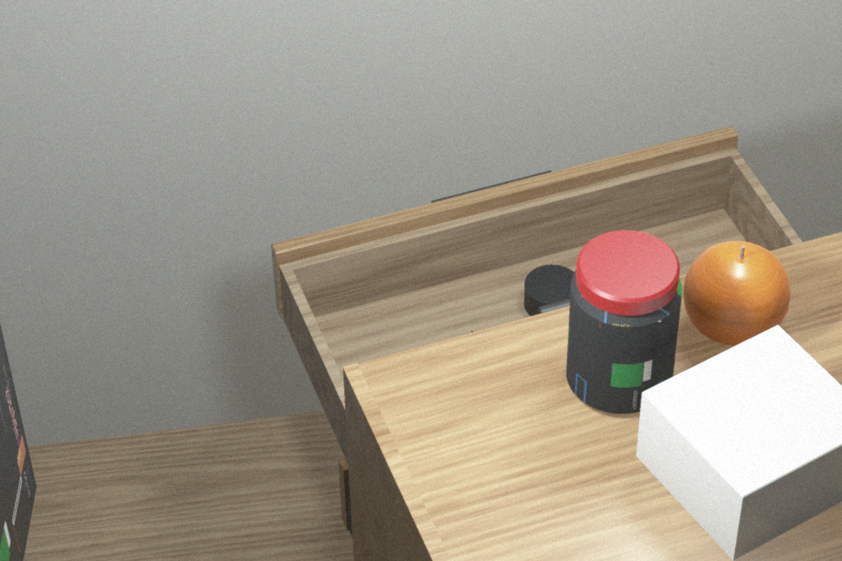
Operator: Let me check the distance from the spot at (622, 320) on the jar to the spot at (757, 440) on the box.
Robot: 0.4 ft
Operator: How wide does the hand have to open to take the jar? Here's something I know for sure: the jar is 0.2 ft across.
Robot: 0.2 ft
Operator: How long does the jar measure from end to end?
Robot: 0.4 ft
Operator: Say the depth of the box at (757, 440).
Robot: 3.7 ft
